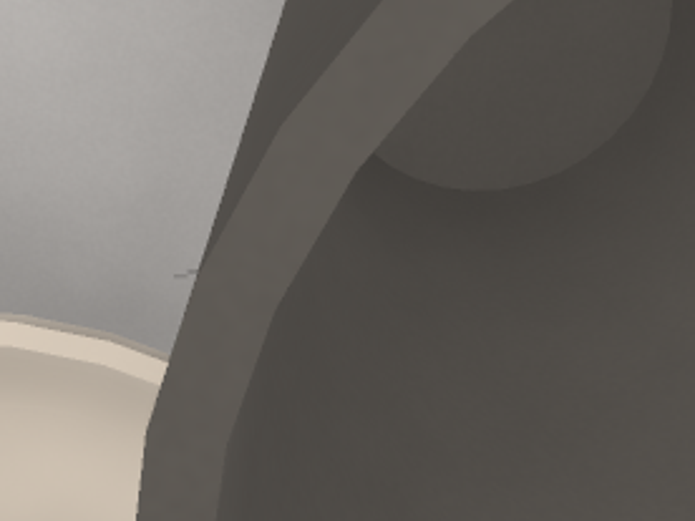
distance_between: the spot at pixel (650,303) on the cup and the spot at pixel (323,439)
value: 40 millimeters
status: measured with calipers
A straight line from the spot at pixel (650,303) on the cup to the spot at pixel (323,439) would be 40 millimeters long.
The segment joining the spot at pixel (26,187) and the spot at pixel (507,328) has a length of 50 millimeters.
